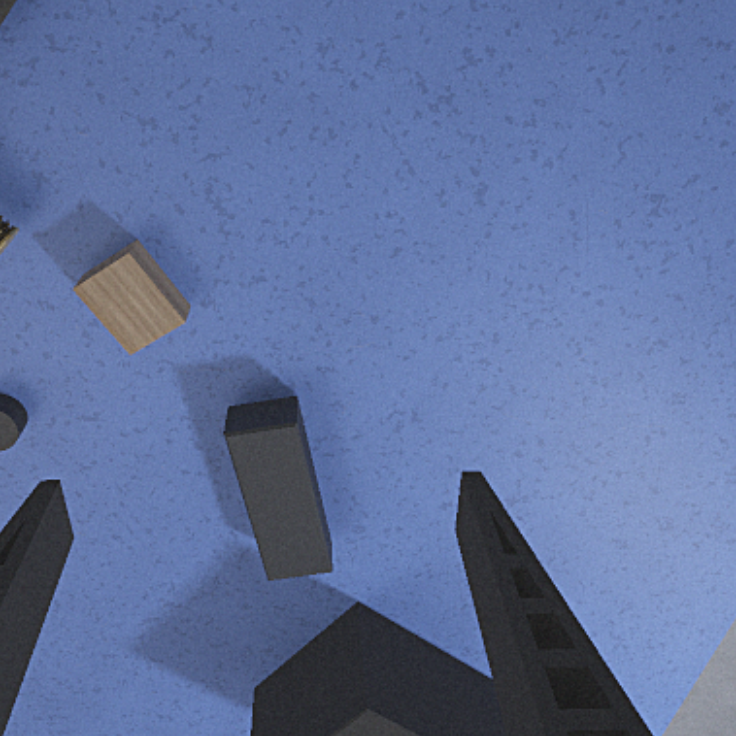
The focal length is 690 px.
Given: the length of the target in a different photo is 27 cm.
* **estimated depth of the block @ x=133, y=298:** 24 cm.
